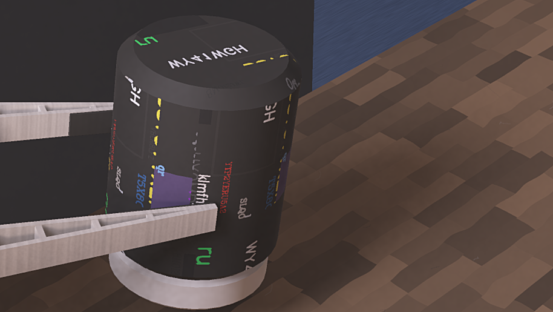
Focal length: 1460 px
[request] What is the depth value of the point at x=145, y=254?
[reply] 585 millimeters, roughly.
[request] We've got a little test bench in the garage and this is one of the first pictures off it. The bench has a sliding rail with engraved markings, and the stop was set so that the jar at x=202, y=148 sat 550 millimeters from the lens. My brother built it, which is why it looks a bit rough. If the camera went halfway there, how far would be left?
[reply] It works out to 275 millimeters.
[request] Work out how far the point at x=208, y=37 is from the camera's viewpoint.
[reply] It's 578 millimeters away.
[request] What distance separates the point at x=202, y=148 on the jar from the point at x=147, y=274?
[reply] It comes to 69 millimeters.
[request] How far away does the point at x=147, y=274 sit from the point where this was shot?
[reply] The depth is 590 millimeters.
